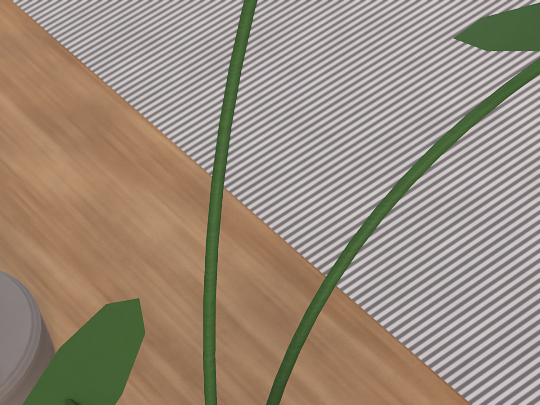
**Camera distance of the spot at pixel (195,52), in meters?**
Around 2.419 metres

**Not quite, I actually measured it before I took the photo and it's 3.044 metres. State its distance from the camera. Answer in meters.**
3.044 metres

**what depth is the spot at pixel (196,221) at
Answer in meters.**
Around 1.276 metres

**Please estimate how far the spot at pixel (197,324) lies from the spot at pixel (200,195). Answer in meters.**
Around 0.121 metres

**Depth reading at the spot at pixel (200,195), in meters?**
Around 1.294 metres

